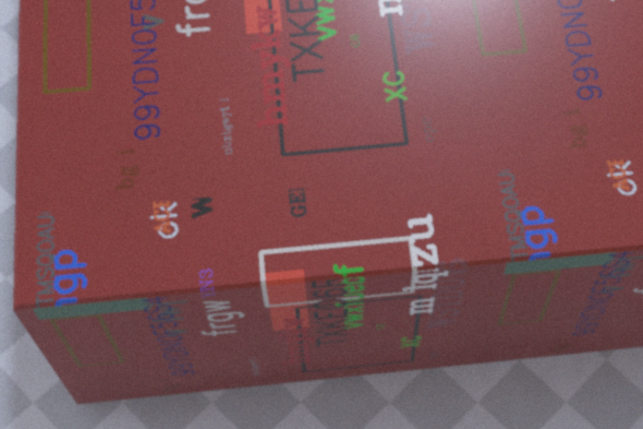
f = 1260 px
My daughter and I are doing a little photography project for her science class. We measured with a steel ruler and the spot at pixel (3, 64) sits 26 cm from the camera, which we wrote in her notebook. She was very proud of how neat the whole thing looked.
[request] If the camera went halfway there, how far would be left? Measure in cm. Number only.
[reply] 13
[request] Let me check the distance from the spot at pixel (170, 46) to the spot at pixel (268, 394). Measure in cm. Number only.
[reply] 6.6
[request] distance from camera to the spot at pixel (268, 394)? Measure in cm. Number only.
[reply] 22.9
